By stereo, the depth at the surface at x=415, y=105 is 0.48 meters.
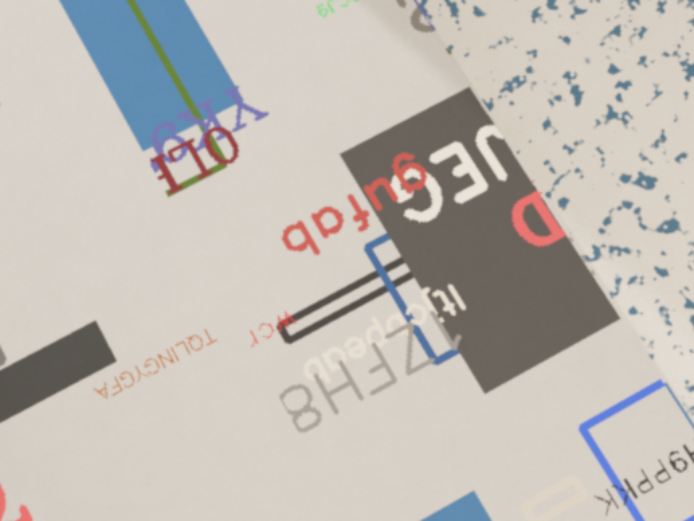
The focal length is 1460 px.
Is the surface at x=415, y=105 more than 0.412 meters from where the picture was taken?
yes
